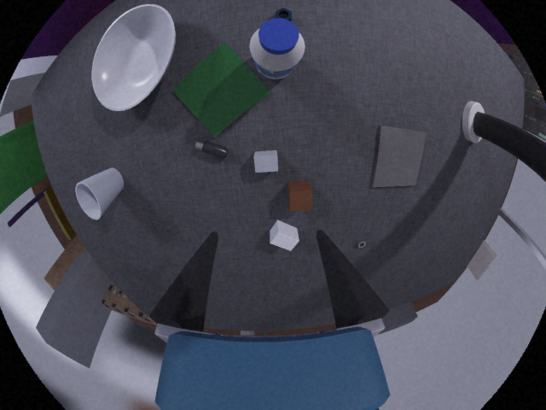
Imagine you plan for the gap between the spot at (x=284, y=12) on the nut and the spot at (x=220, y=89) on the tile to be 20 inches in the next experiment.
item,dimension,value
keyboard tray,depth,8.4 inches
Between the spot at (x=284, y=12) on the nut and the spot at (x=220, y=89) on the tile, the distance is 5 inches.
